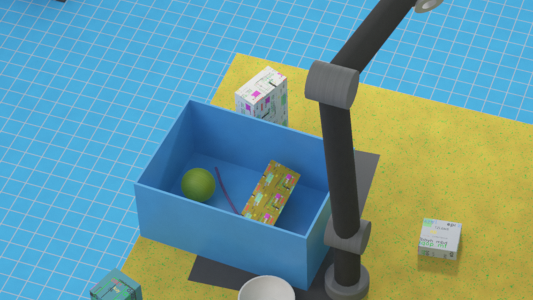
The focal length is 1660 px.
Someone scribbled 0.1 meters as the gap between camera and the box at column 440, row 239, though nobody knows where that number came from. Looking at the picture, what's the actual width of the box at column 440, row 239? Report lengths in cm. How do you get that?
Depth ≈ 345.0 cm
Edges: (420, 236), (459, 242)
Span in the image = √((459 - 420)² + (242 - 236)²) = 39 px
Physical span = depth · span in the image / focal length = 345.0 · 39 / 1660 = 8.1 cm
